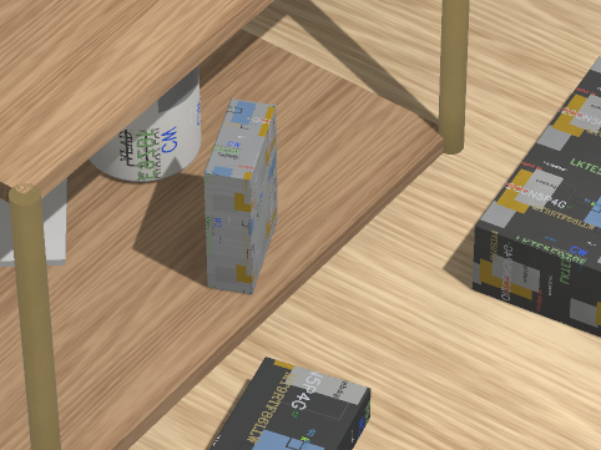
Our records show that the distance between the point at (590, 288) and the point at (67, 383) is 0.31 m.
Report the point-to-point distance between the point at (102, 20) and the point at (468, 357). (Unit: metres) 0.32 m.
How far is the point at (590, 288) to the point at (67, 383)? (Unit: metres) 0.31 m.
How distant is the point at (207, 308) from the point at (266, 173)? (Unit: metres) 0.09 m.
